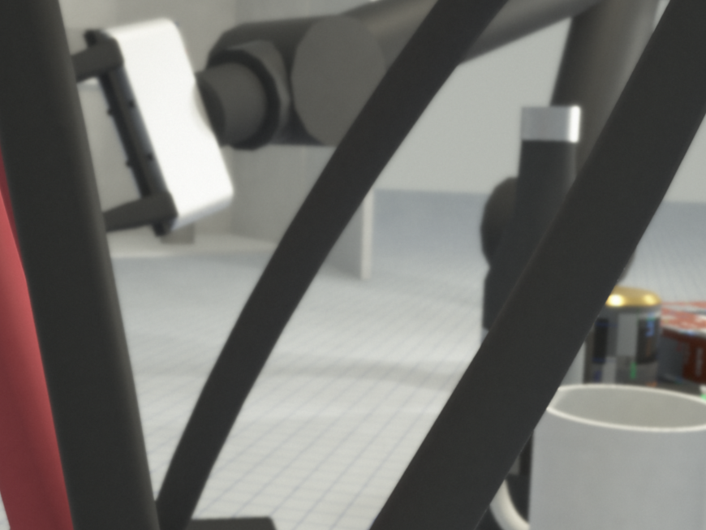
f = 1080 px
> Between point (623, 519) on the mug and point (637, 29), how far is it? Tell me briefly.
They're about 614 millimetres apart.
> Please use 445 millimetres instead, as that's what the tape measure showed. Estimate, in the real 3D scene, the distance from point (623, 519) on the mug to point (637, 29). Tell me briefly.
I get 445 millimetres.
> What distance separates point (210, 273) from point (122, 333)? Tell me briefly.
It comes to 1160 millimetres.
